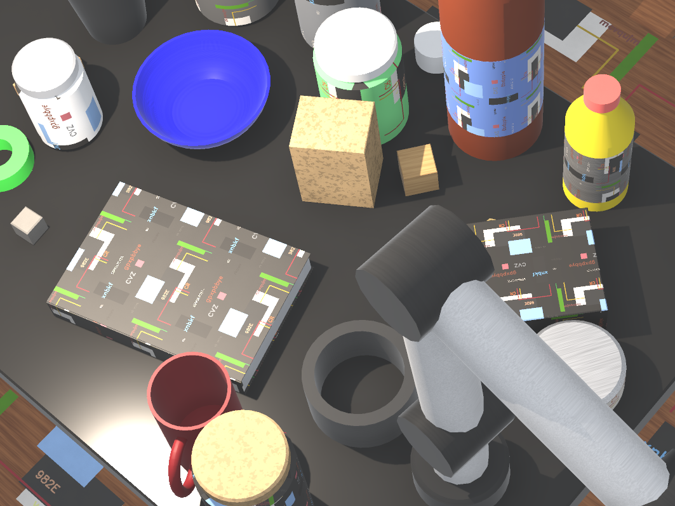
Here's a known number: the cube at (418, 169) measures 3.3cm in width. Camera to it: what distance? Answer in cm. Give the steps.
Actual size = 3.3 cm (as stated)
Endpoints: (400, 173), (436, 166)
Apparent size = √((436 - 400)² + (173 - 166)²) = 37 px
Focal length ≈ 1570 px
Distance = focal length × actual size / apparent size = 1570 × 3.3 / 37 = 140.0 cm
